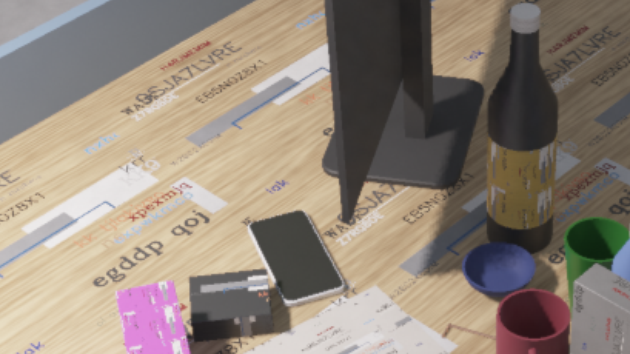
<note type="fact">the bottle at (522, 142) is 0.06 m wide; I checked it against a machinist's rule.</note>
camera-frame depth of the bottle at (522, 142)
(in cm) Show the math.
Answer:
Actual span ≈ 6.0 cm, as given
Opposite edges: (489, 126), (556, 129)
Span in the image = √((556 - 489)² + (129 - 126)²) = 67 px
Focal length ≈ 1500 px
Distance = focal length · actual span / span in the image = 1500 · 6.0 / 67 = 134.3 cm
